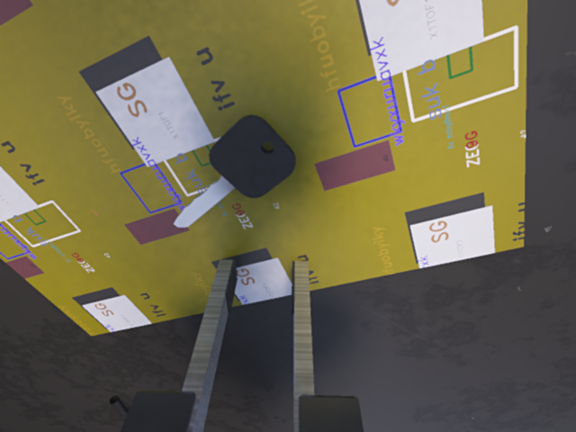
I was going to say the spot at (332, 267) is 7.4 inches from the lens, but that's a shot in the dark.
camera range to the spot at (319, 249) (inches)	4.8
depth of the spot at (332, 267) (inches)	4.9
